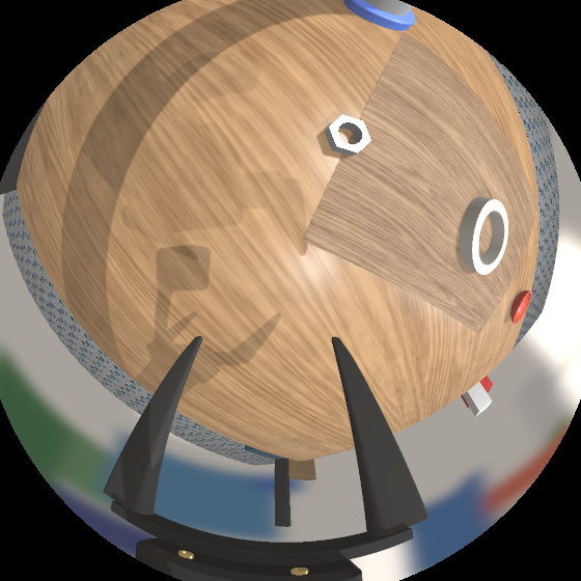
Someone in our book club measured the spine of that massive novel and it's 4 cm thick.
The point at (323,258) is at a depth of 19 cm.
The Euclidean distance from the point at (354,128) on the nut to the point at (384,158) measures 4 cm.
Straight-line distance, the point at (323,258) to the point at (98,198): 29 cm.
